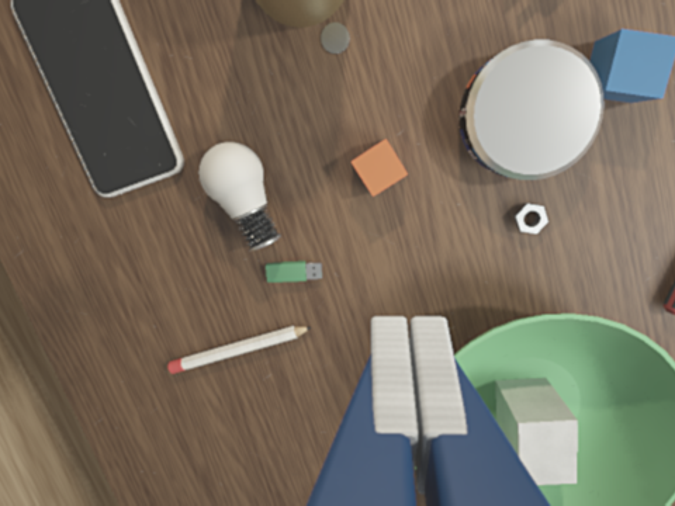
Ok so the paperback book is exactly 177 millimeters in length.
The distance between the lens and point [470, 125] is 294 millimeters.
